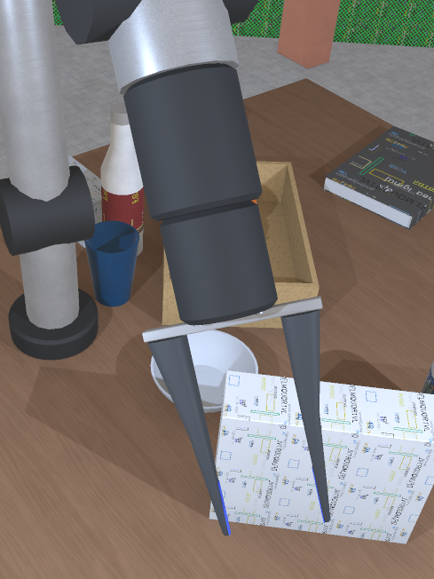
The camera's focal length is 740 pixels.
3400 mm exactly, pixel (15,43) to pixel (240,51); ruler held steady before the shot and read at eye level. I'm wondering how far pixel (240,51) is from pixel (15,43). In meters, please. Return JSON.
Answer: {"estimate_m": 3.4}
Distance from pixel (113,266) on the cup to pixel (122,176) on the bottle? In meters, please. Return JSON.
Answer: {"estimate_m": 0.13}
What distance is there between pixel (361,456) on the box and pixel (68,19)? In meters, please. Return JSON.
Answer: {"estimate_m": 0.471}
